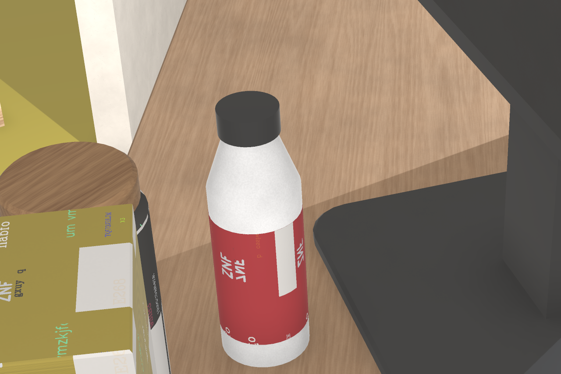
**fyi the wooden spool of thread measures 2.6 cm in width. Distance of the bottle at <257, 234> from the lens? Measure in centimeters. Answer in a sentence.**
The scene depth at the bottle at <257, 234> is 59.9 cm.

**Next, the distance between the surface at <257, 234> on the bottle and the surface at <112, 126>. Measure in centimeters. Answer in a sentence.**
The segment joining the surface at <257, 234> on the bottle and the surface at <112, 126> has a length of 190.2 cm.

